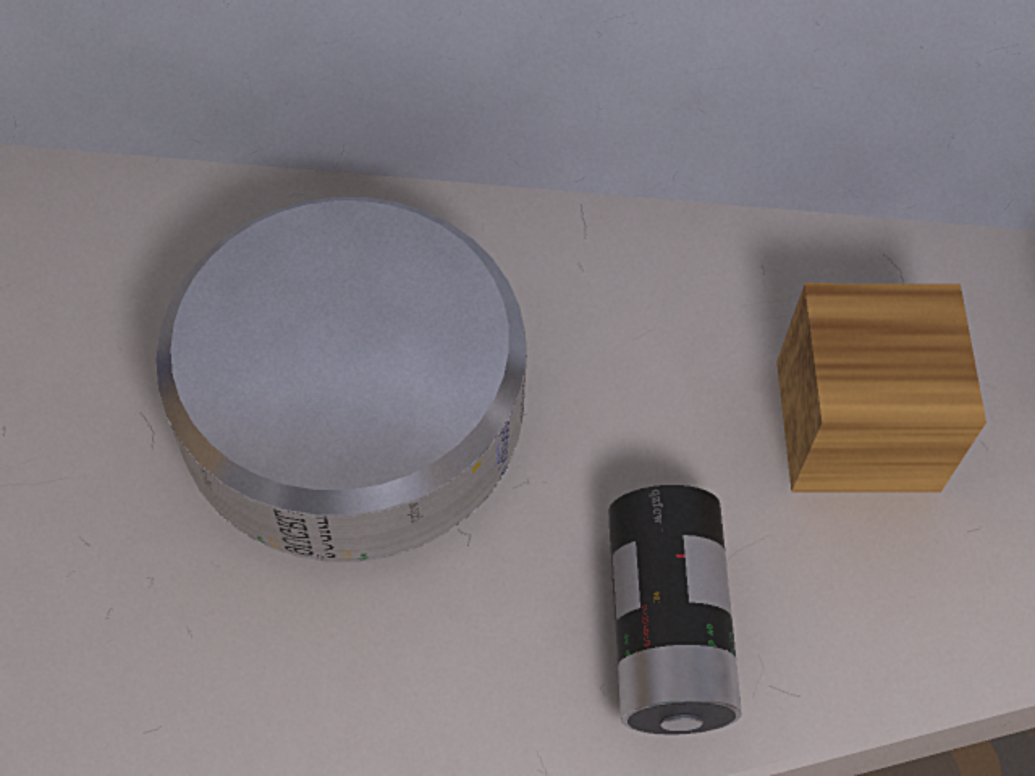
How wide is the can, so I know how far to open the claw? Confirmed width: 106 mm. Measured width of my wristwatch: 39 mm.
You said it's 106 mm.
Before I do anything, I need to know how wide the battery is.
32 mm
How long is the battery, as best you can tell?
It's 69 mm long.
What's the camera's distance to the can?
422 mm.
